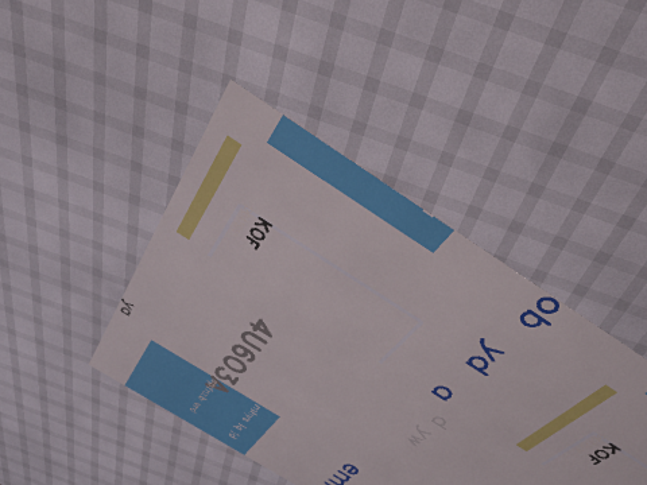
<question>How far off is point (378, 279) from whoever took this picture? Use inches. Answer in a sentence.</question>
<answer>I'd estimate 10.6 in.</answer>
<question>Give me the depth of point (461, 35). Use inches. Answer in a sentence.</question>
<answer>It's roughly 8 in from the lens.</answer>
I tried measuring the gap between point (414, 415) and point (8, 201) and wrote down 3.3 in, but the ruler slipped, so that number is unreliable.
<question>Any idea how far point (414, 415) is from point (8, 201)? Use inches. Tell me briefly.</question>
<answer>roughly 9.1 in</answer>
